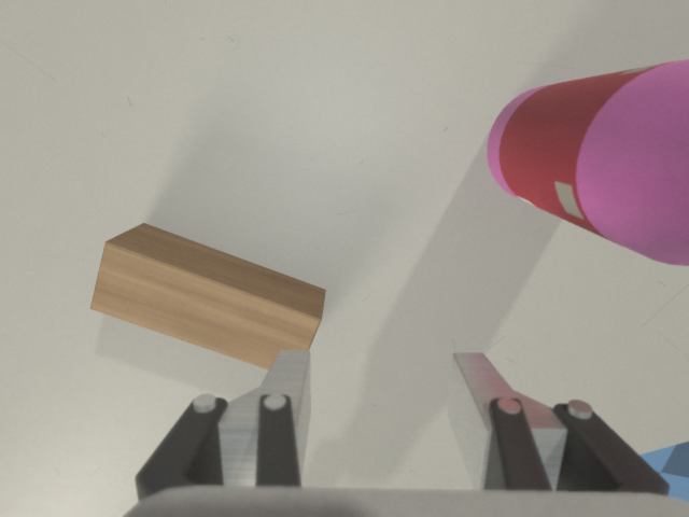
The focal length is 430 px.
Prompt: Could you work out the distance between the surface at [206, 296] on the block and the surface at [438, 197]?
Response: 10 cm

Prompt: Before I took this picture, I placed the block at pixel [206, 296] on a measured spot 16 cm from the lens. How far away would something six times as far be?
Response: 96 cm

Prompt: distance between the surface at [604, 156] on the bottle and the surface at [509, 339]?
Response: 12.4 cm

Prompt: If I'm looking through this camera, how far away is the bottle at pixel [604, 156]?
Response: 9.3 cm

